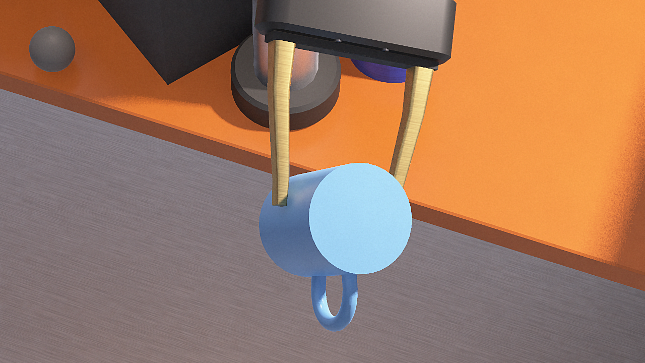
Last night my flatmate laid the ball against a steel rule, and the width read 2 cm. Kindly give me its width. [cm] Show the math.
True size ~ 2.0 cm (as stated)
Answer: 2.0 cm
